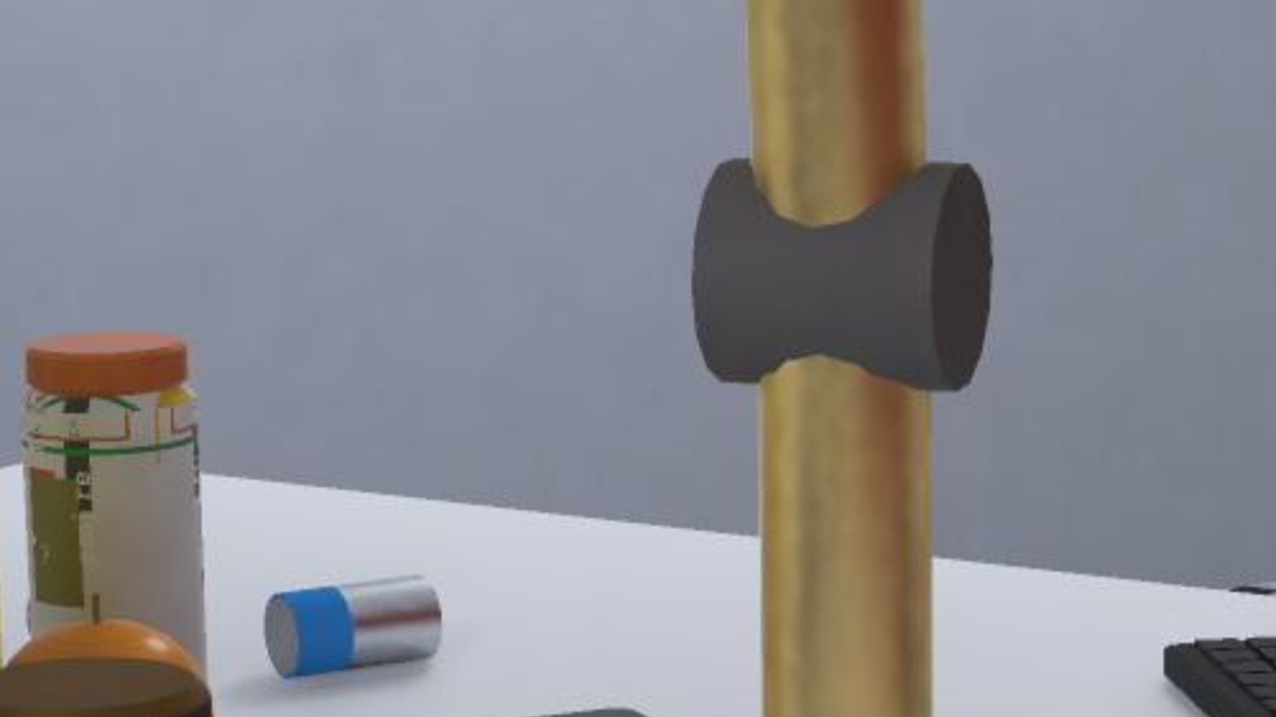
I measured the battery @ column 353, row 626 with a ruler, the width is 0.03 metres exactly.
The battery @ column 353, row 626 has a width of 0.03 metres.
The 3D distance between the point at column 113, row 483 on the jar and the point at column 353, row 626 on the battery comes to 0.18 metres.
